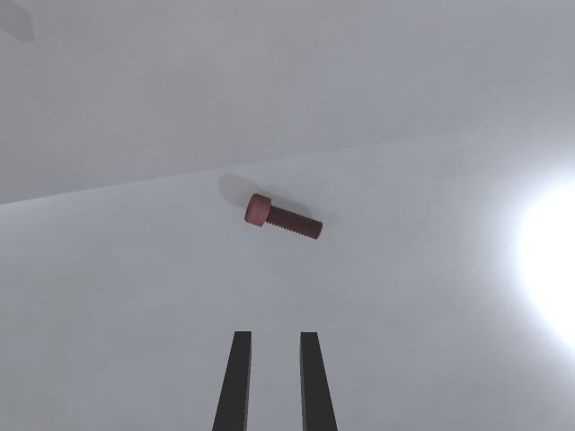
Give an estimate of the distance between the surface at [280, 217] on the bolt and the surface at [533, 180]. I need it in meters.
Close to 0.132m.

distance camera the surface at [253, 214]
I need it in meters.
The surface at [253, 214] sits about 0.249m away.

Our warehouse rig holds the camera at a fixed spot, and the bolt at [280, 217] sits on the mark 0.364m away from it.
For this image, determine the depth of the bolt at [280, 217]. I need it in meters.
It's 0.364m away.

